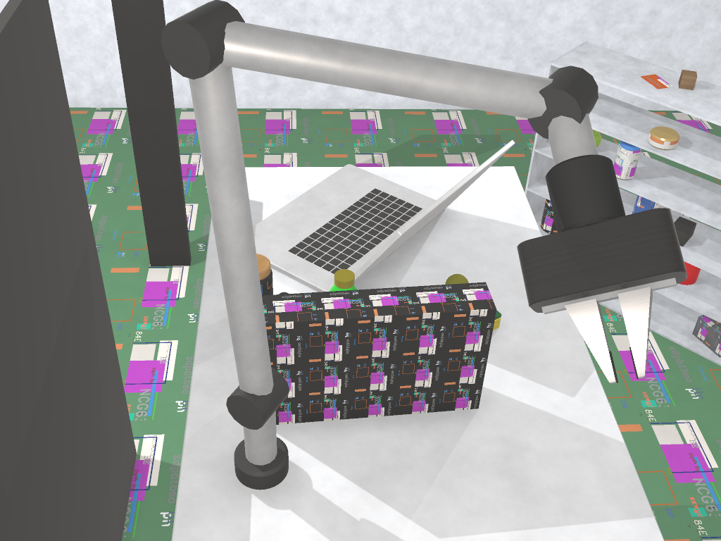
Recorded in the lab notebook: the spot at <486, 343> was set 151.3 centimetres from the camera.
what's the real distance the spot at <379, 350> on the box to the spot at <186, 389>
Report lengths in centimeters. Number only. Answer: 192.2
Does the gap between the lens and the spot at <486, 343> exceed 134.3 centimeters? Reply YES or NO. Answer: YES.
